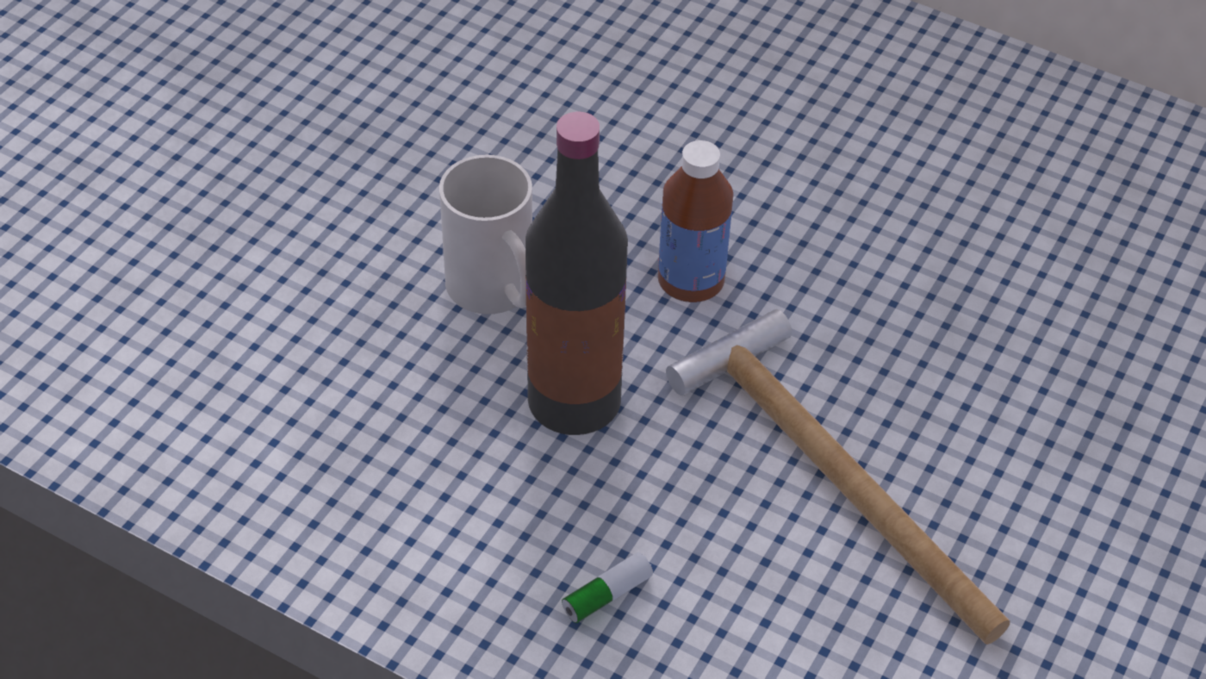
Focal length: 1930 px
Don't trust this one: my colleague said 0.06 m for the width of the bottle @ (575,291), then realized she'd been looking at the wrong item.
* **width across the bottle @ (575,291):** 0.07 m.
